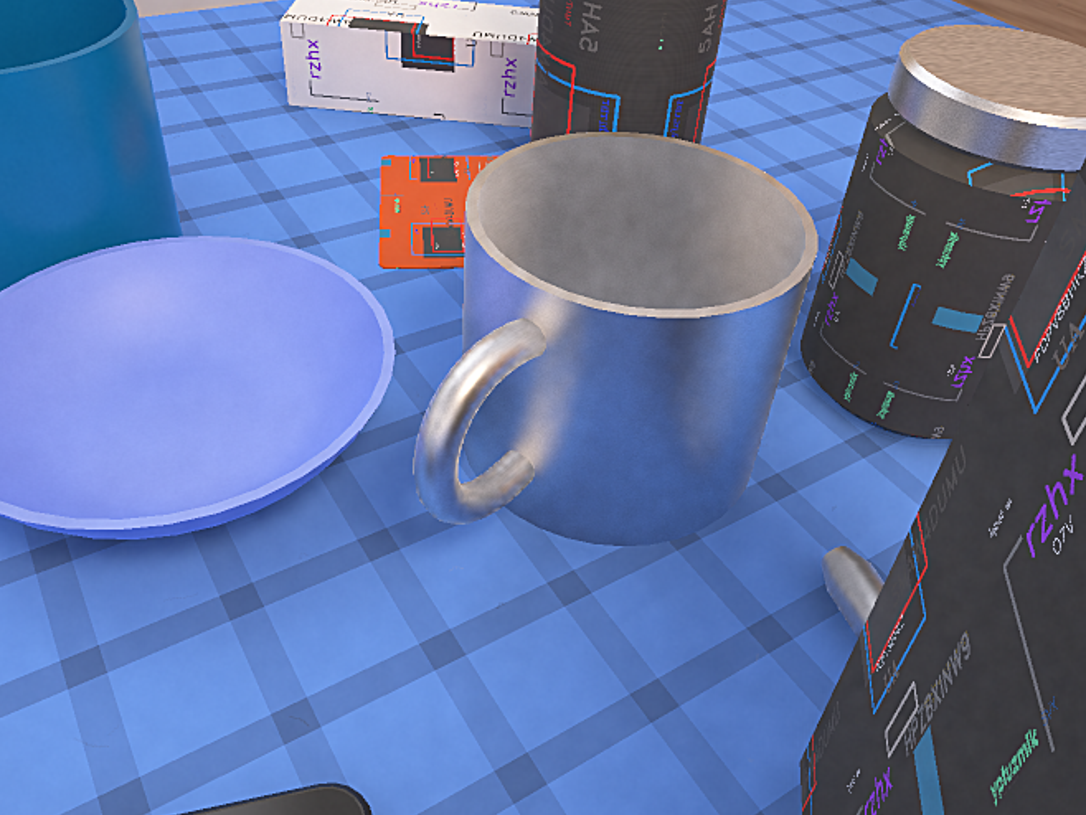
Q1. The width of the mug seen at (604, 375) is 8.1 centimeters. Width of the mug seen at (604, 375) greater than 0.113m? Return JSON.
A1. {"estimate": false}

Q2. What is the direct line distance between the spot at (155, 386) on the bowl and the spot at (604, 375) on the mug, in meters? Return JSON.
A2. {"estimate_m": 0.146}

